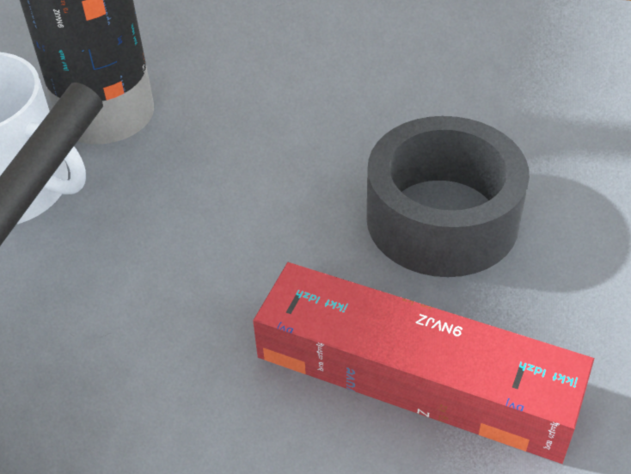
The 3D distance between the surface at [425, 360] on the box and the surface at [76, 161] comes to 26.4 centimeters.
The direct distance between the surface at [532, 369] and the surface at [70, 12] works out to 37.4 centimeters.
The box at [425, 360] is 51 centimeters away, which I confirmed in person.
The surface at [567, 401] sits 49 centimeters from the camera.
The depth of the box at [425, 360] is 51 centimeters.
